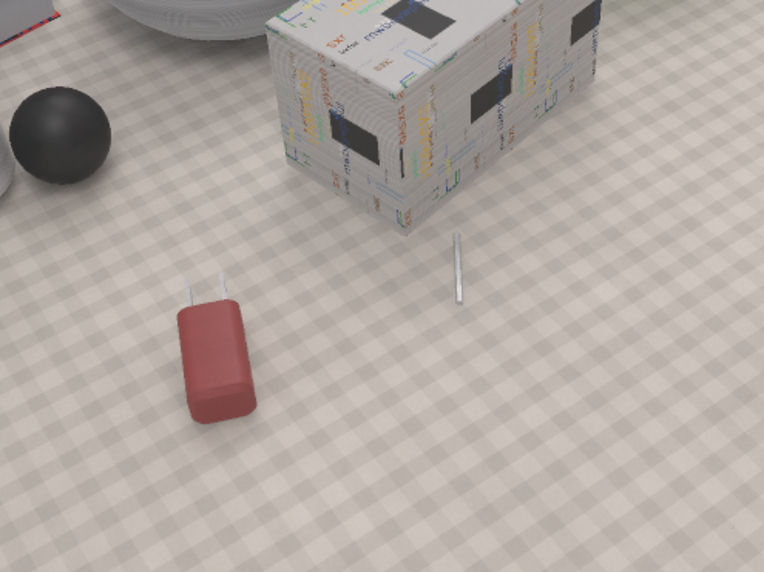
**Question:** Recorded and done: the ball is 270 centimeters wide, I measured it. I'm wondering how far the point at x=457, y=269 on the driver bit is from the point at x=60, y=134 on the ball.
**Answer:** Around 16.5 centimeters.

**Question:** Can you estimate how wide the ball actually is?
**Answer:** 270 centimeters can't be right. It looks like about 3.8 centimeters.

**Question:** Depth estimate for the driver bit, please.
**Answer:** About 45.6 centimeters.

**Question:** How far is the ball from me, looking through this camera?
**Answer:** It's about 47 centimeters away.

